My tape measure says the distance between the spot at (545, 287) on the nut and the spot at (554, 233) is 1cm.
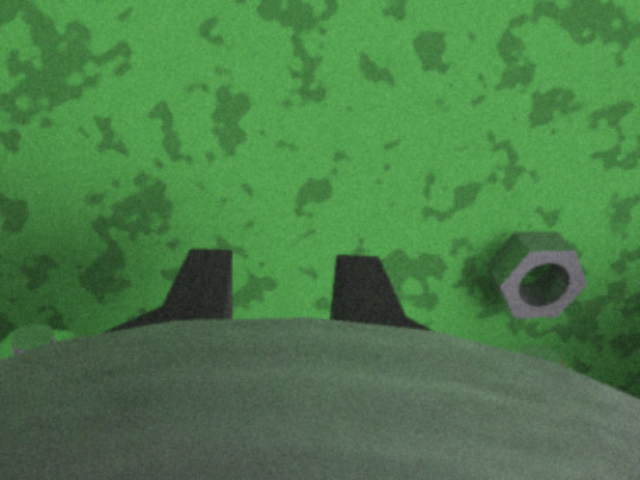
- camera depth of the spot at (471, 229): 12.5cm
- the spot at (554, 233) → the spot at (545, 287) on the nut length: 1cm
